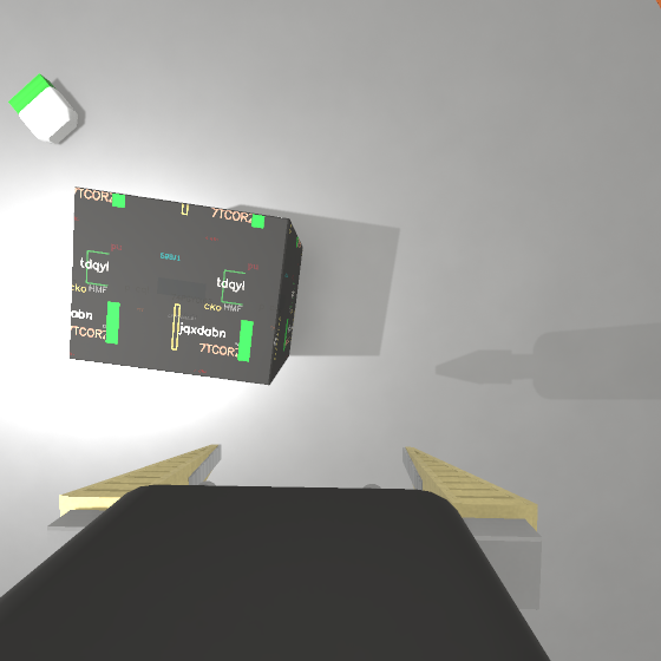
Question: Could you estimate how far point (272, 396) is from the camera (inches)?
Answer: 9.4

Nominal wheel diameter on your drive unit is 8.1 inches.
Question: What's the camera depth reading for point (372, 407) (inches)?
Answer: 9.5

